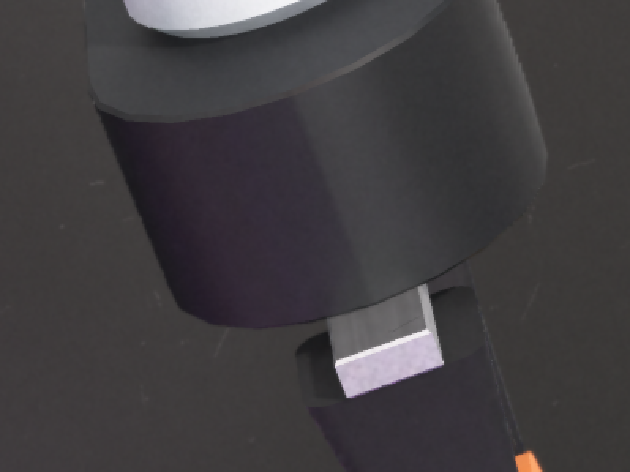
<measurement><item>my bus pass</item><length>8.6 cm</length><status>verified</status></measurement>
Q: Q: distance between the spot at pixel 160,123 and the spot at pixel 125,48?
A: 2.9 cm
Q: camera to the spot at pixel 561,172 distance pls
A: 117.7 cm
